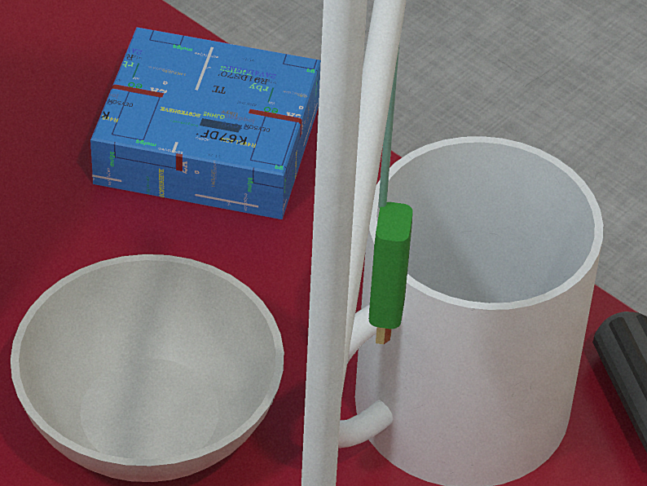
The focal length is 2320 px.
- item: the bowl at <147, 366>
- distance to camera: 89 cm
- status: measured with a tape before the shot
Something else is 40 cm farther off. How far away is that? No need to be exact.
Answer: 129 cm.
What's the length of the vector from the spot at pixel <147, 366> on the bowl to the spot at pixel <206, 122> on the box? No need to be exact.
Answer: 11 cm.
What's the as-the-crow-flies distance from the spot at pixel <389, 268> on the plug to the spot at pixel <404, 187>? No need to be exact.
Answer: 14 cm.
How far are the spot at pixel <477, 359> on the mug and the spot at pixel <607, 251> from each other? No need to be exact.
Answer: 99 cm.
